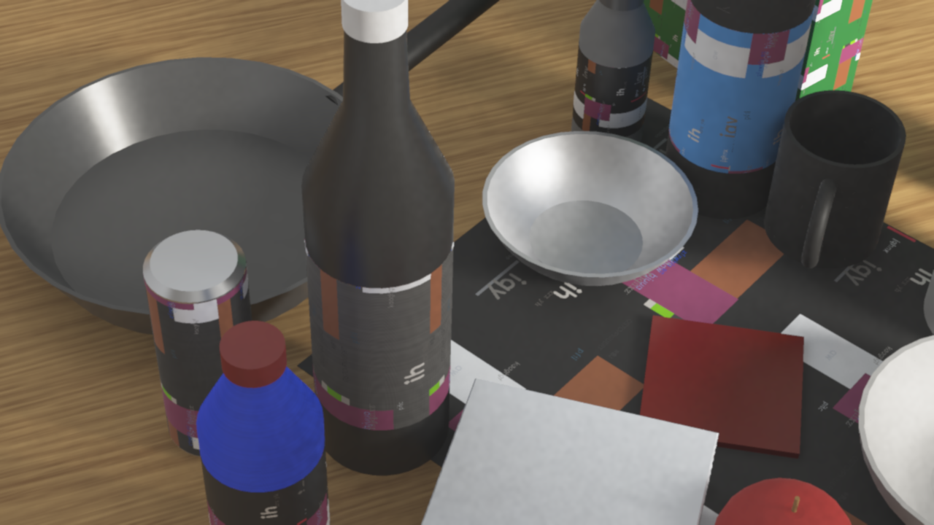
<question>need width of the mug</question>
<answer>7.2 cm</answer>
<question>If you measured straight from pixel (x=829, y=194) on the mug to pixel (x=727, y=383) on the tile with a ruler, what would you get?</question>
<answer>13 cm</answer>
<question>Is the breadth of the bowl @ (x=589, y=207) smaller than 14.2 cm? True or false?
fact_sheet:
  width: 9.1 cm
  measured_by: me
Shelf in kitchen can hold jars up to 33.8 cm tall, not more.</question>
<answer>true</answer>
